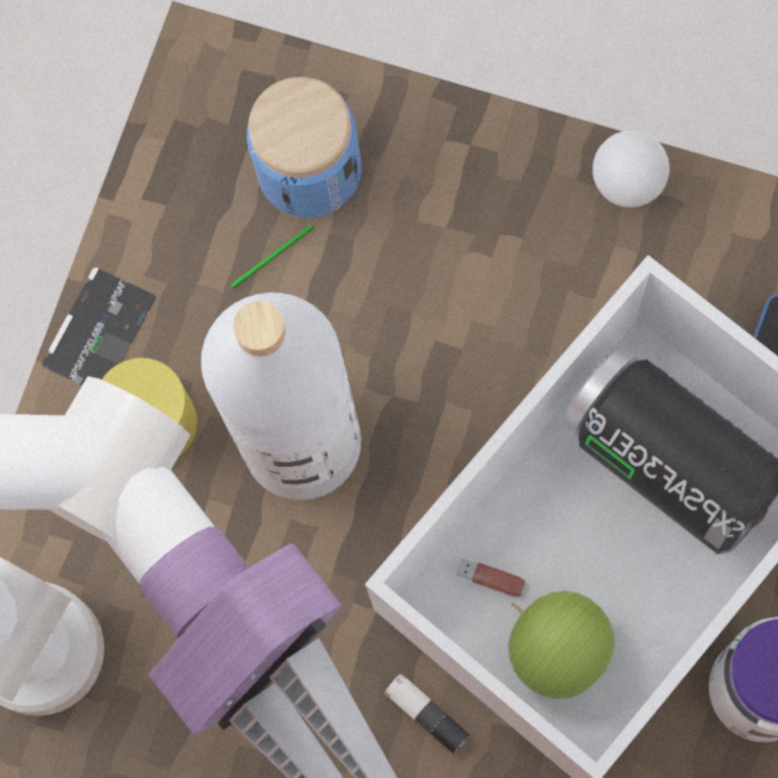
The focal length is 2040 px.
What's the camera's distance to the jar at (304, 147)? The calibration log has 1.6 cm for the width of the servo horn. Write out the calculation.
Real size ≈ 7.8 cm
Endpoints: (251, 158), (357, 136)
Size in the image = √((357 − 251)² + (158 − 136)²) = 108 px
Depth = focal length × real size / size in the image = 2040 × 7.8 / 108 = 147.3 cm
